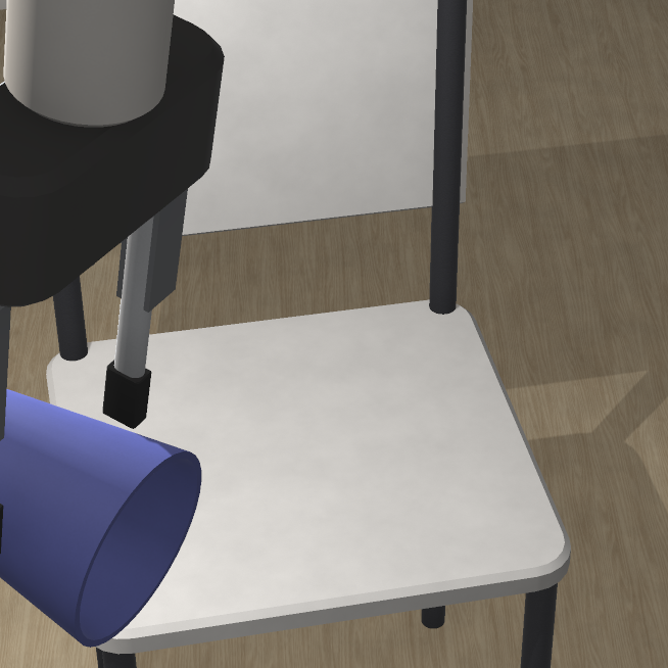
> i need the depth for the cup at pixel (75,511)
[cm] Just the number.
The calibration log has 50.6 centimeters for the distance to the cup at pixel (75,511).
50.6
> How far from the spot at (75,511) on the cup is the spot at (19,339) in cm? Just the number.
148.5
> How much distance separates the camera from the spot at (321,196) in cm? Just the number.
136.8
